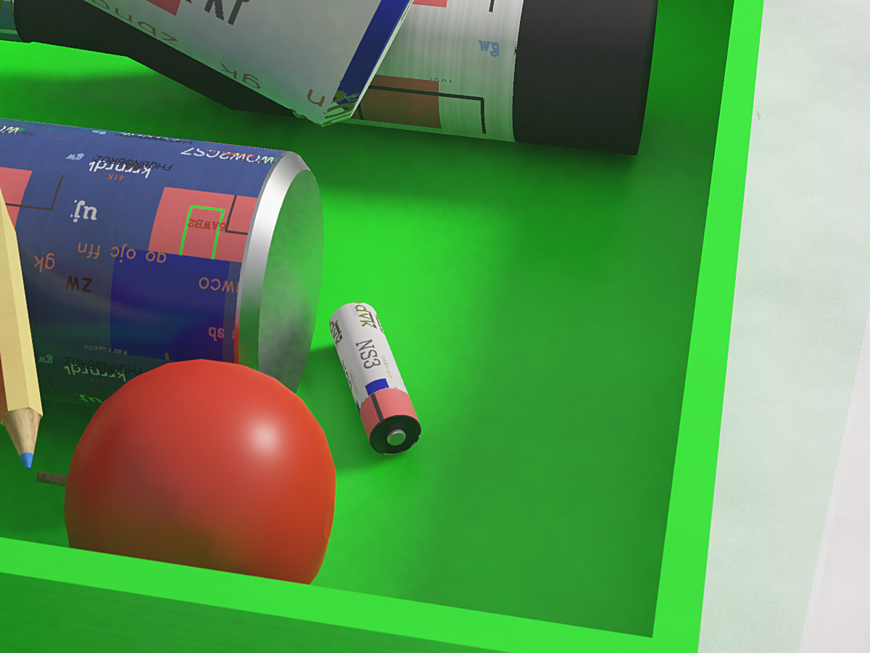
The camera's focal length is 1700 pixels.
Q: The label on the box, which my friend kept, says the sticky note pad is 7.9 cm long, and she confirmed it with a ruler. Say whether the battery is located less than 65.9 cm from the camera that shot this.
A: yes
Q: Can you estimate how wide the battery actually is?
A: approx. 1.4 cm
